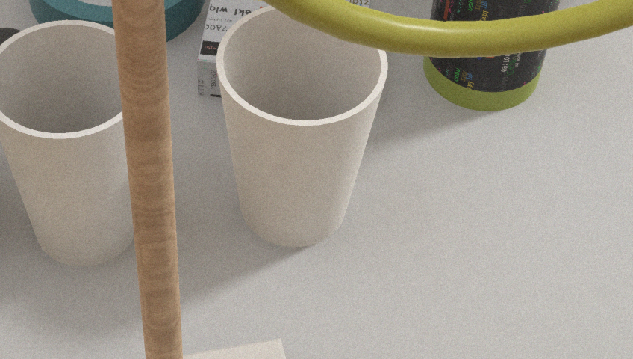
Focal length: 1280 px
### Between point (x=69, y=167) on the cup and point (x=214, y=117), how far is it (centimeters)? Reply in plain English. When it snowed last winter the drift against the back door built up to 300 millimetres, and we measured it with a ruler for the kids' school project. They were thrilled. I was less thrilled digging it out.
As the crow flies, point (x=69, y=167) on the cup to point (x=214, y=117) is 14.5 centimeters.

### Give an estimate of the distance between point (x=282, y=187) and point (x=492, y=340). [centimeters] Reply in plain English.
Between point (x=282, y=187) and point (x=492, y=340), the distance is 12.1 centimeters.

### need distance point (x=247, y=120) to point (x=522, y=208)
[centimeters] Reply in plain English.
Point (x=247, y=120) and point (x=522, y=208) are 16.9 centimeters apart.

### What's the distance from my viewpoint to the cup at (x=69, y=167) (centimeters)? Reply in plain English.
The depth at the cup at (x=69, y=167) is 53.8 centimeters.

